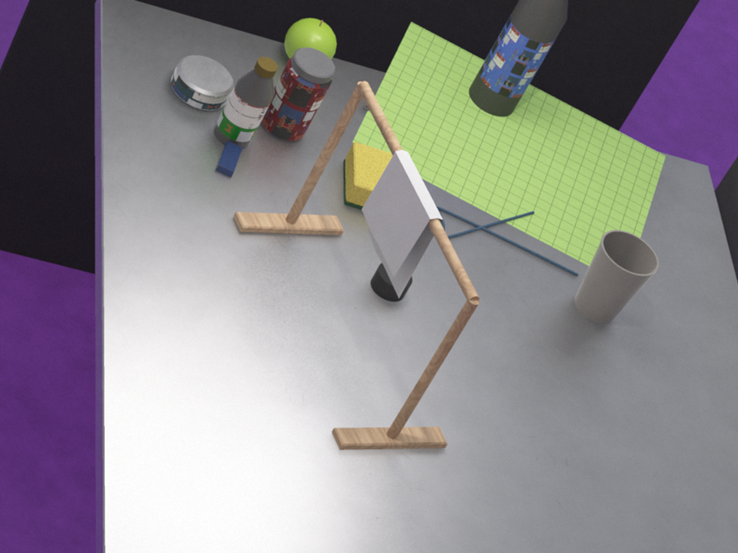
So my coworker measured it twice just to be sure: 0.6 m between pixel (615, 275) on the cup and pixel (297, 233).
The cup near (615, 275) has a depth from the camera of 5.1 m.
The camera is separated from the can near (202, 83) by 5.1 m.
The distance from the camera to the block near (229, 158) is 5 m.
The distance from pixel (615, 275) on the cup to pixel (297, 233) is 0.6 m.
